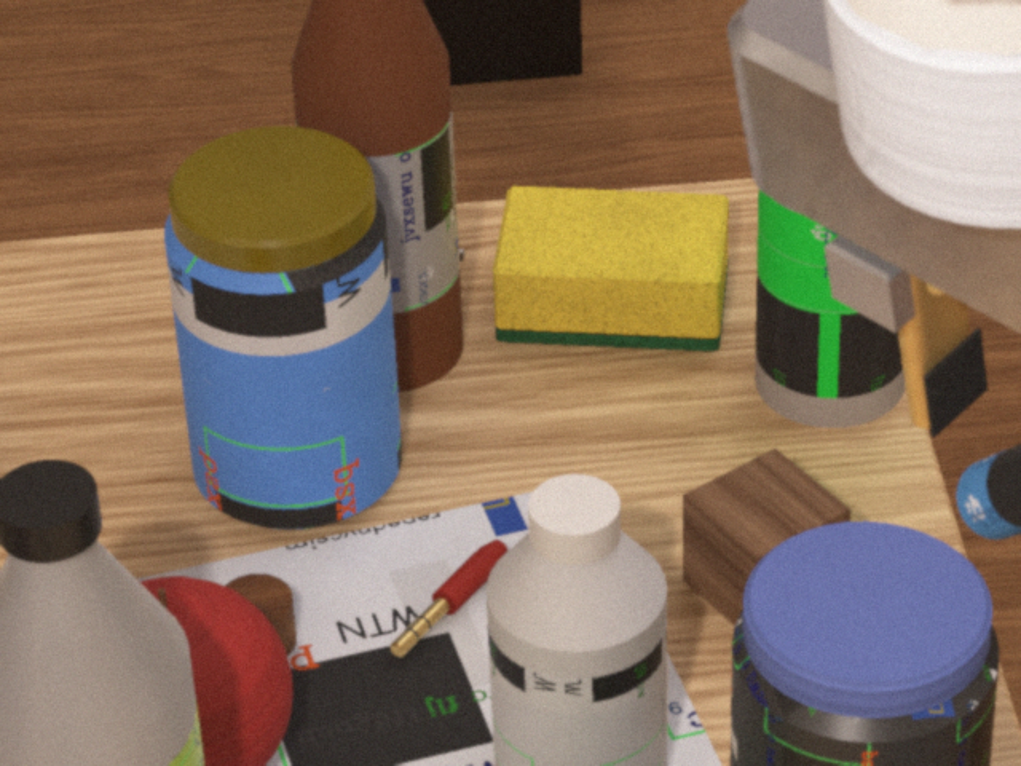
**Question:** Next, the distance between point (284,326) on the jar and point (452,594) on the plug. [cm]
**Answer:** 11.7 cm

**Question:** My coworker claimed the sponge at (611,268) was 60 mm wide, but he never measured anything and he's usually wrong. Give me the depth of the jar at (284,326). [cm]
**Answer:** 118.3 cm

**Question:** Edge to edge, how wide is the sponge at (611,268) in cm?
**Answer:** 9.2 cm

